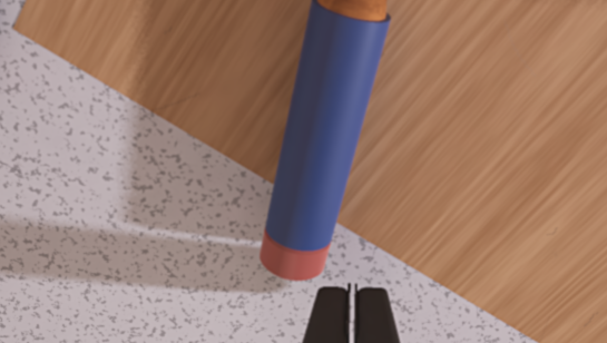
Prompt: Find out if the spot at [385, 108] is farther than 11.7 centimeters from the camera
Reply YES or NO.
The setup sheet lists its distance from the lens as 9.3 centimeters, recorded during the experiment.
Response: NO.

